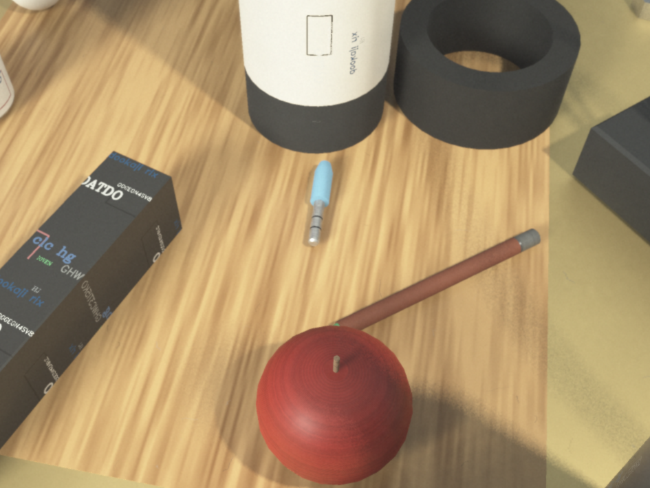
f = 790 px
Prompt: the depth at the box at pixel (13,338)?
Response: 350 millimetres

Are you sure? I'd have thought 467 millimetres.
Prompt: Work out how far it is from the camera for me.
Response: 350 millimetres

